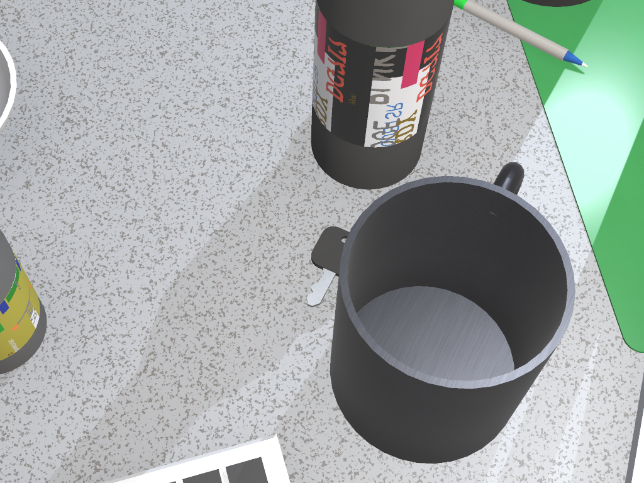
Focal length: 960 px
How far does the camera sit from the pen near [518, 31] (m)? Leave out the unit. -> 0.548
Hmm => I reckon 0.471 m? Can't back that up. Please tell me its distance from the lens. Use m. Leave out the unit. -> 0.548
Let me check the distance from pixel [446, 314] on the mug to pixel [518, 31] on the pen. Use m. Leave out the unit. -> 0.182
